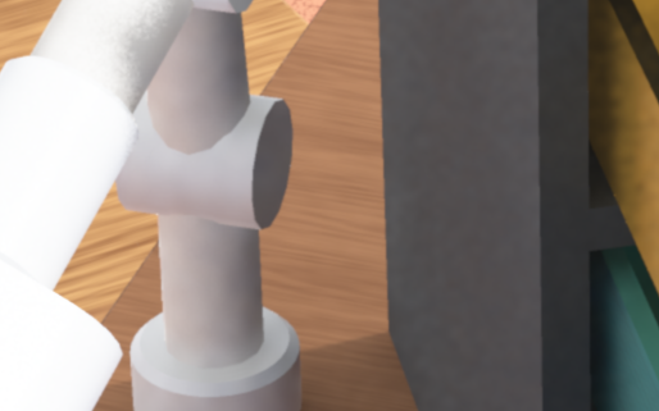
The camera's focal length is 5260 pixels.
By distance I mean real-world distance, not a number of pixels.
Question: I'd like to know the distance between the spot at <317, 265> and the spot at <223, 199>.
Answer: 0.18 metres

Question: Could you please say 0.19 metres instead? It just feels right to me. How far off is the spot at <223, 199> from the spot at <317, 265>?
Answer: 0.18 metres

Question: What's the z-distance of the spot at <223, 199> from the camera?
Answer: 2.04 metres

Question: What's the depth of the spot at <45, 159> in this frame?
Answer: 1.74 metres

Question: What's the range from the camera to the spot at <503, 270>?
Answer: 1.89 metres

